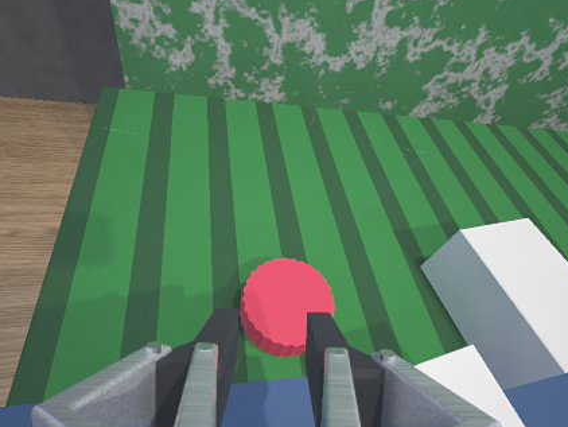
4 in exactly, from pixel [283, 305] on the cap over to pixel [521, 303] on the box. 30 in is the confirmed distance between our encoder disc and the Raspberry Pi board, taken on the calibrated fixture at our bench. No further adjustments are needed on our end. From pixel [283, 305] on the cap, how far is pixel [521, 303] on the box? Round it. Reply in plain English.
I get 4 in.
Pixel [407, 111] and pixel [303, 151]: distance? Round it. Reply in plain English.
I get 10 in.
